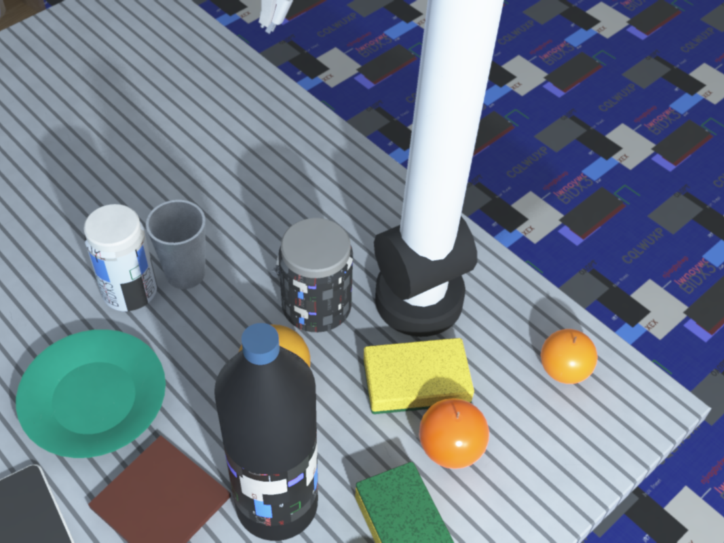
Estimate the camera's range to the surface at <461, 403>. Roughly 1.02 m
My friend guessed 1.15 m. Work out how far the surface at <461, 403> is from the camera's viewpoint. Roughly 1.02 m
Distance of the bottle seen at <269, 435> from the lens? Roughly 0.81 m
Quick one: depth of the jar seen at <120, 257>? Roughly 1.07 m
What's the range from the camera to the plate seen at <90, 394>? Roughly 1.09 m
